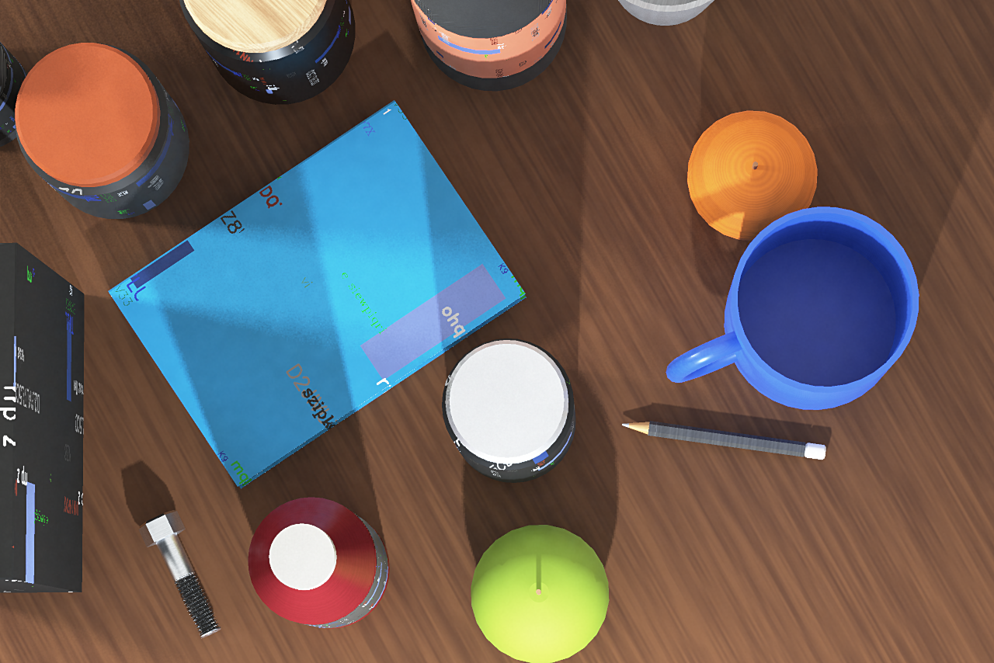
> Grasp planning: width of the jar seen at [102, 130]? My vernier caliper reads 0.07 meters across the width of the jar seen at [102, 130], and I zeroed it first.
0.07 meters
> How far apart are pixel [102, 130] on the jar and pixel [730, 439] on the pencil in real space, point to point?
0.34 meters
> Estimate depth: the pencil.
1.74 meters
